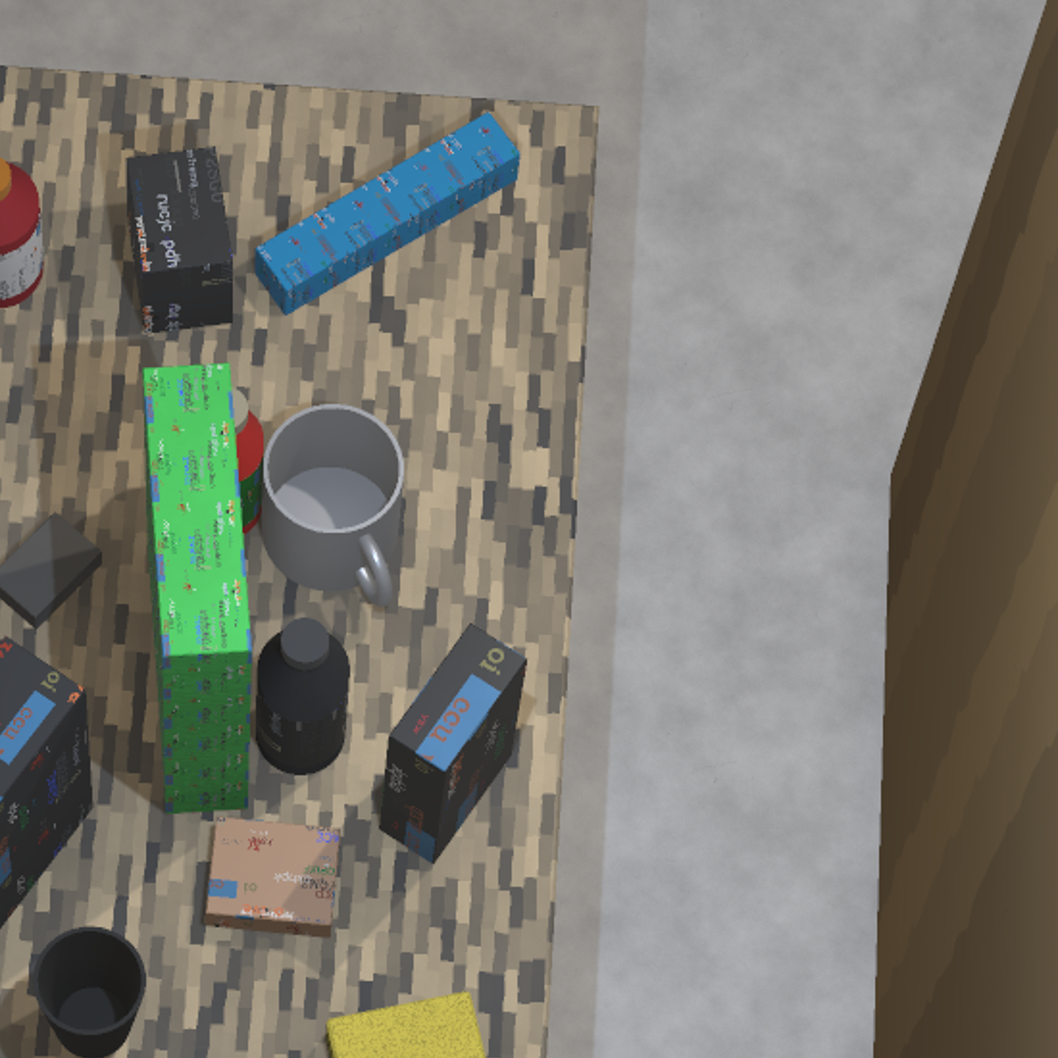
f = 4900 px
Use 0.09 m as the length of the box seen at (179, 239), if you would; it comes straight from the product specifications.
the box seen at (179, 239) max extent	0.09 m
